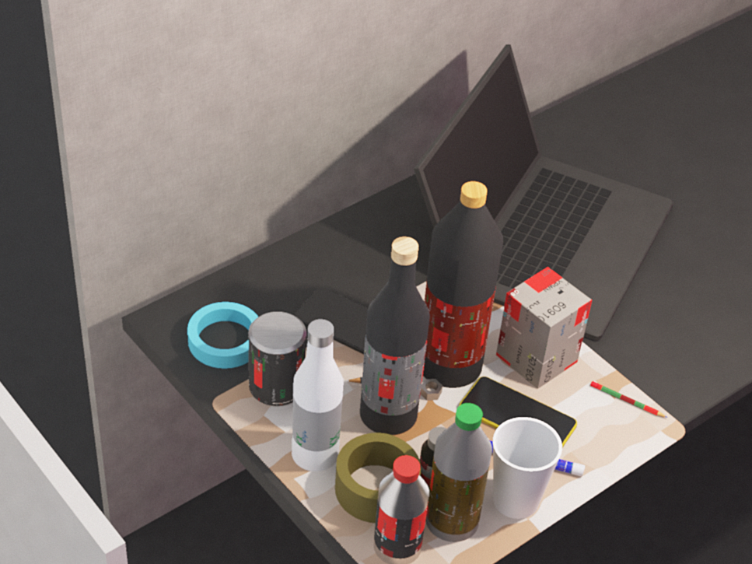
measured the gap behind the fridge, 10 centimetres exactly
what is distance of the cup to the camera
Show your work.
Physical span ≈ 7.2 cm
Opposite edges: (493, 468), (554, 468)
Span in pixels = 554 − 493 = 61 px
Focal length ≈ 1490 px
Distance from the camera = focal length × physical span ÷ span in pixels = 1490 × 7.2 ÷ 61 = 175.9 cm
